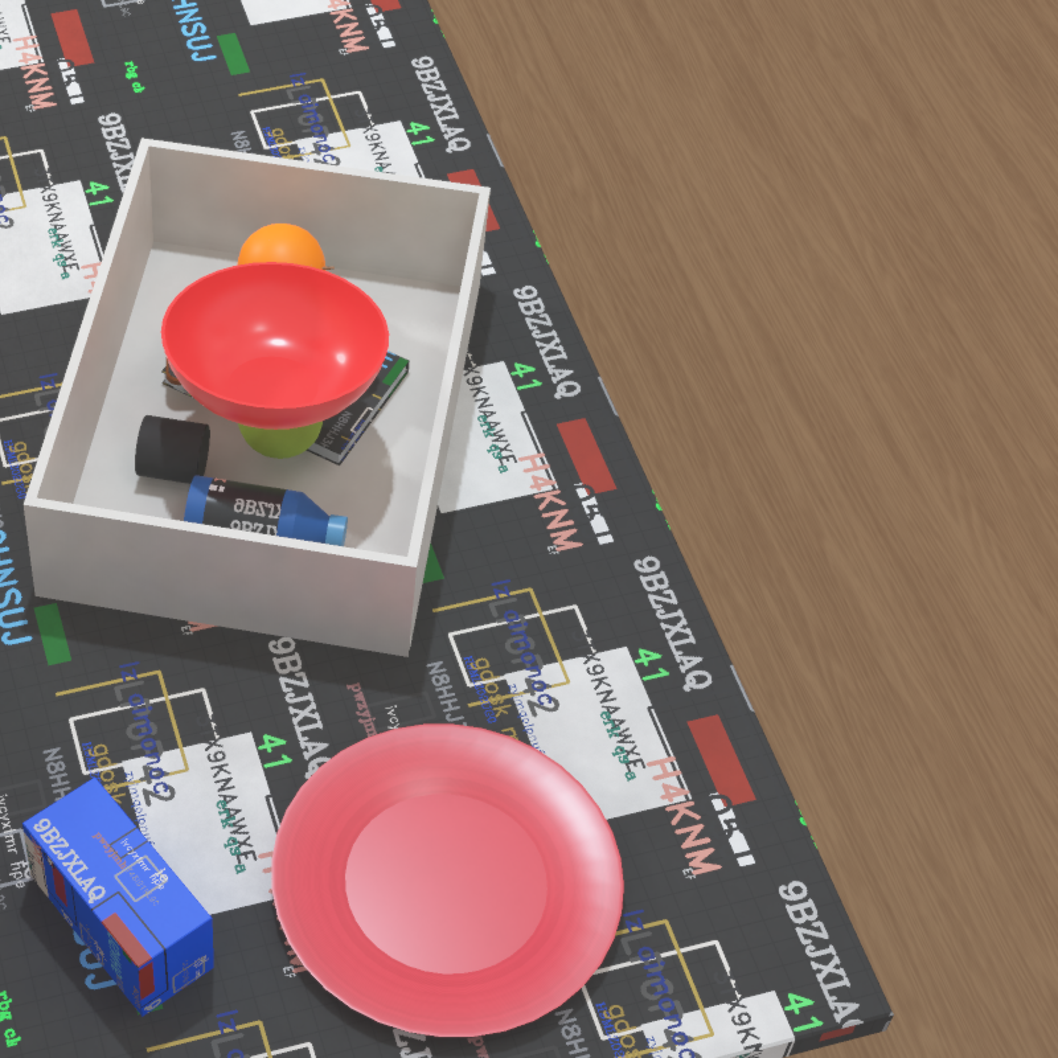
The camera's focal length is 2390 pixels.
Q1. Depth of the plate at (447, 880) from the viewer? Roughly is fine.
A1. 1.7 meters.

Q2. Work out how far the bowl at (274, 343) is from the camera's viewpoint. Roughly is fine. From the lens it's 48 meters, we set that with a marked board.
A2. That 48 meters doesn't fit this picture. I'd estimate 1.9 meters.

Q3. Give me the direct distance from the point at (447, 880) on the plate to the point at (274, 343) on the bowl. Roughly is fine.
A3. 0.5 meters.

